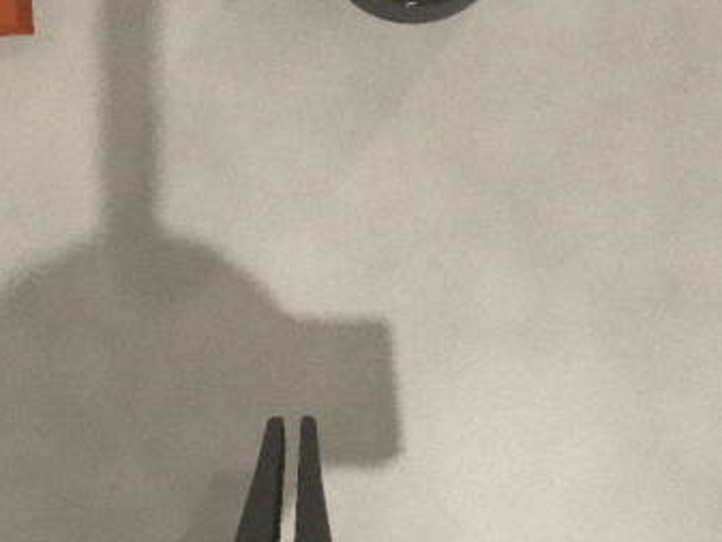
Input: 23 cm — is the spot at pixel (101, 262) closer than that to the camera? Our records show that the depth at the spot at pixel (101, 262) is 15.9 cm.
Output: yes
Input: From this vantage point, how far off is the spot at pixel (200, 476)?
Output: approximately 16.4 cm
